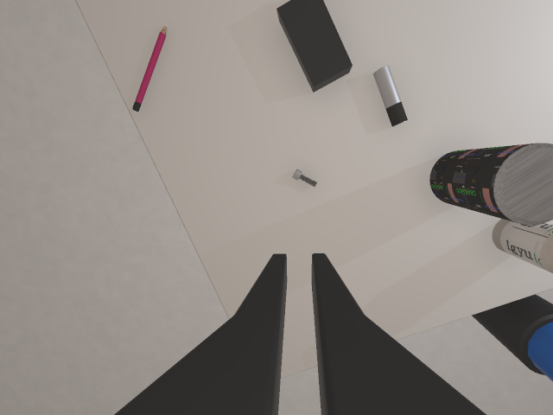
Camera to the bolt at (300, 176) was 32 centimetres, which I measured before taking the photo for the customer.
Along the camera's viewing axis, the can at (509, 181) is 18.8 centimetres out.
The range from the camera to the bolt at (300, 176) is 32 centimetres.
